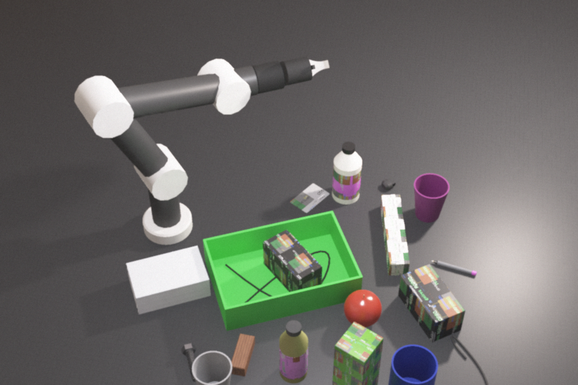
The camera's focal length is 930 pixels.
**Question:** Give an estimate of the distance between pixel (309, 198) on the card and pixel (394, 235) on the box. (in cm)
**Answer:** 25 cm.

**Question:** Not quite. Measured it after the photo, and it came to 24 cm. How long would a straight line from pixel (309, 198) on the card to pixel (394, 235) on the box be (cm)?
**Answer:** 24 cm.

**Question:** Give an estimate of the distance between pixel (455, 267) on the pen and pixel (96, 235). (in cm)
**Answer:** 80 cm.

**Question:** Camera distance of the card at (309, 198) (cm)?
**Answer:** 217 cm.

